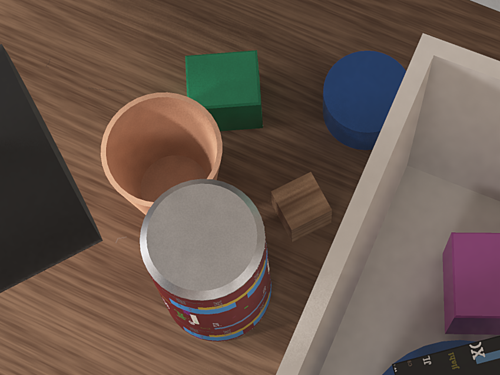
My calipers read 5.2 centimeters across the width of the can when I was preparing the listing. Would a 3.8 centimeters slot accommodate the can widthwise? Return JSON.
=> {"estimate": false}
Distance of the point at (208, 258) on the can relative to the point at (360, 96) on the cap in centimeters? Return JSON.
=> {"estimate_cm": 14.5}
